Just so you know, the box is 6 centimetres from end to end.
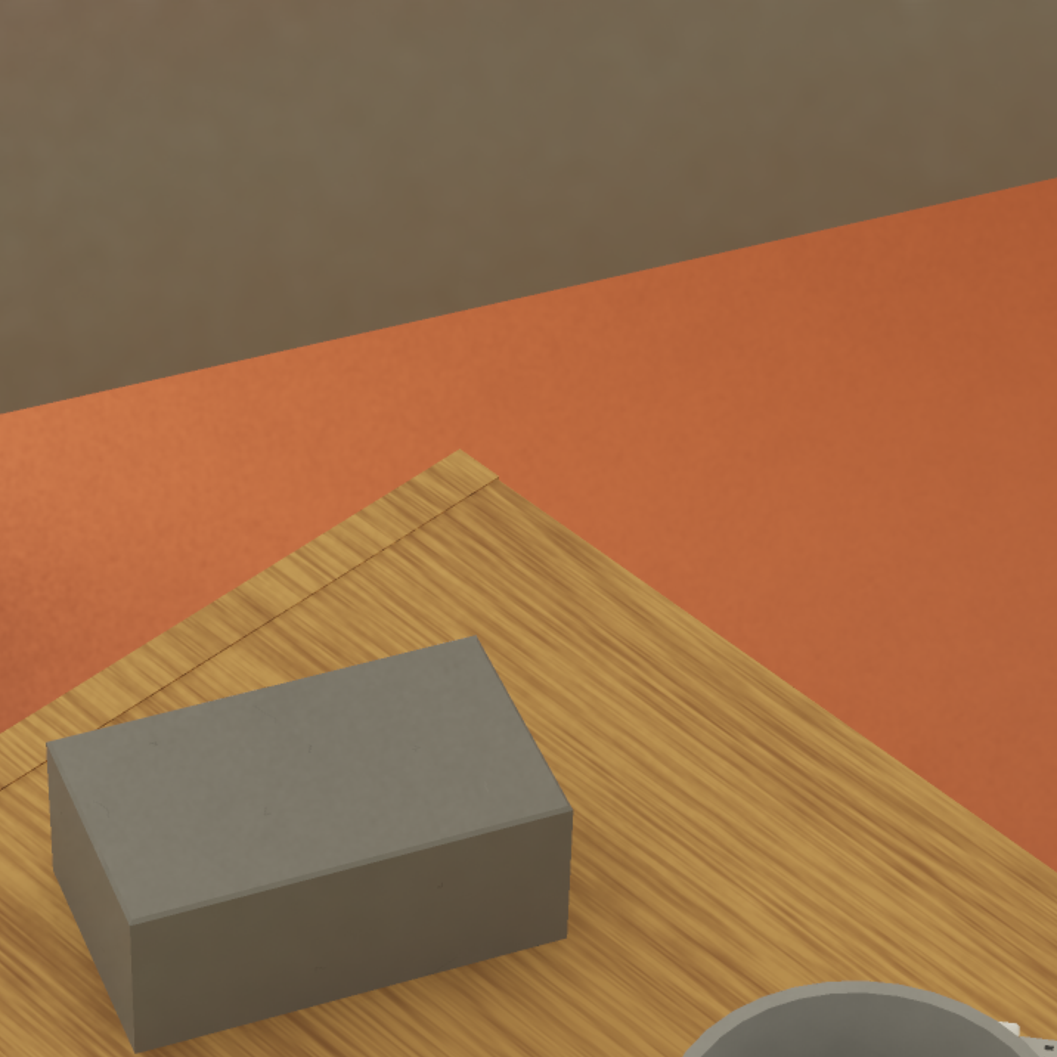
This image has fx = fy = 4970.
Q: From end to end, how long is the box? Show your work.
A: Real size ≈ 6.0 cm, as given
Answer: 6.0 cm
